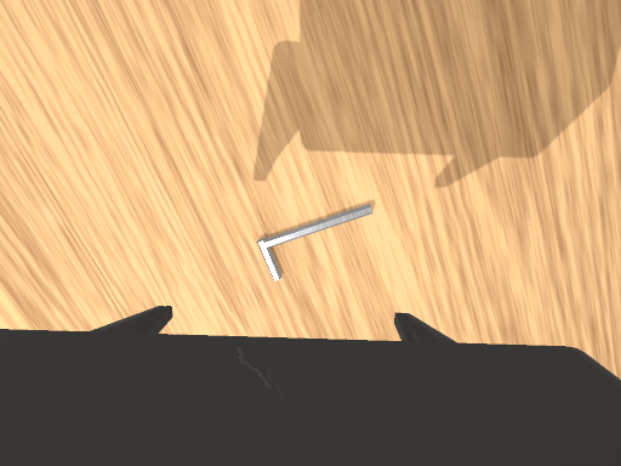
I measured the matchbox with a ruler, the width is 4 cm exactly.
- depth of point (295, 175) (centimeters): 14
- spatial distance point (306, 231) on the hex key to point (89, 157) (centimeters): 10
